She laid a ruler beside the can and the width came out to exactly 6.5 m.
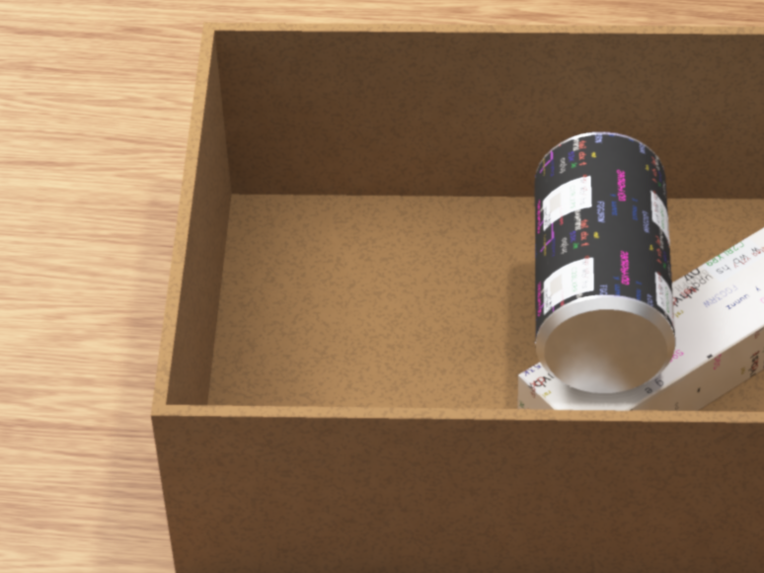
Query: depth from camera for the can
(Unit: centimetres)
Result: 111.2 cm
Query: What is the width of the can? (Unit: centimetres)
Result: That 6.5 m doesn't fit this picture. I'd estimate 6.5 cm.
